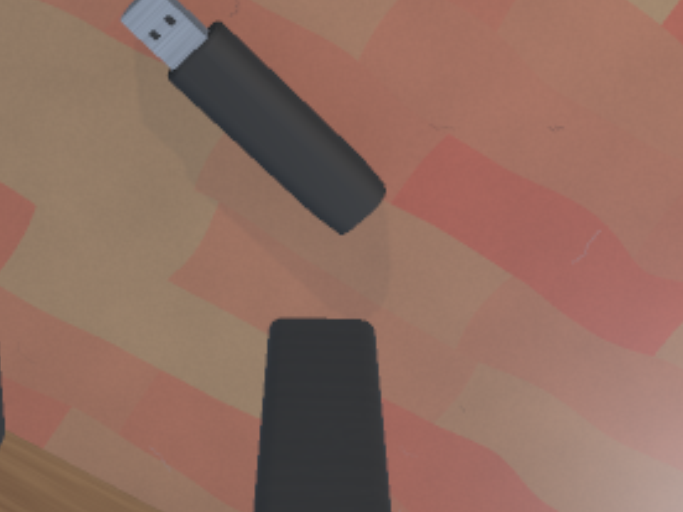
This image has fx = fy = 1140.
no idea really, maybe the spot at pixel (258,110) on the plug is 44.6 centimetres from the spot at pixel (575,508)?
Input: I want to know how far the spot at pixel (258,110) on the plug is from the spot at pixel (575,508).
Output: 10.8 centimetres
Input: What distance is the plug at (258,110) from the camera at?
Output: 18.5 centimetres
